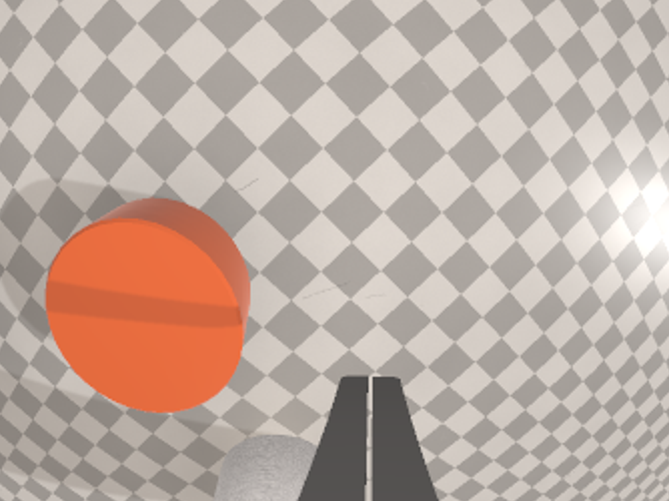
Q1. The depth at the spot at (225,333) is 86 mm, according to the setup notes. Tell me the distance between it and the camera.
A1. 86 mm

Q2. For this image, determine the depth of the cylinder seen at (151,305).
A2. ~83 mm

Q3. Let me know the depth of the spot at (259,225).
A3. ~102 mm

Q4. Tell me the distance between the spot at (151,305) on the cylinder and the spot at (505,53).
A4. ~100 mm

